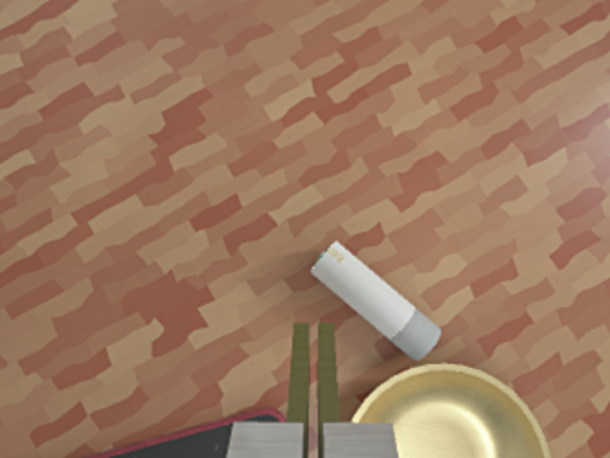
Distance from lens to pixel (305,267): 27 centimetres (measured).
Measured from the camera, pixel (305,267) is 27 centimetres away.
